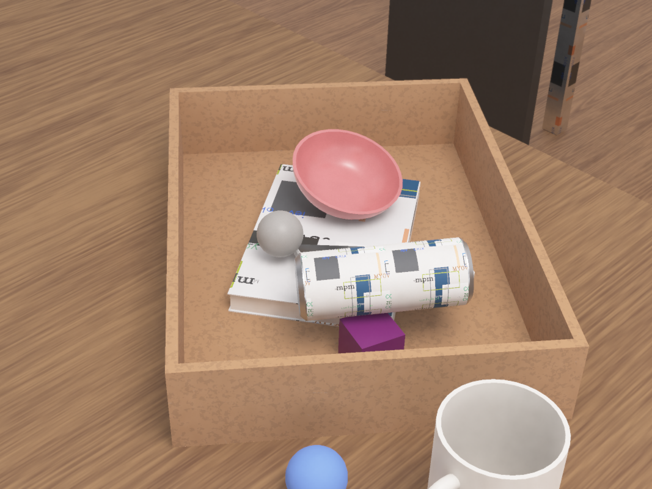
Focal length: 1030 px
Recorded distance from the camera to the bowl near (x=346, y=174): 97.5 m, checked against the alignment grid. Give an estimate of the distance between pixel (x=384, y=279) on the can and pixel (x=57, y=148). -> About 45 centimetres.
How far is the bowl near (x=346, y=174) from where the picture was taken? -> I think there's been a mix-up: it looks like 97.5 centimetres, not 97.5 m.
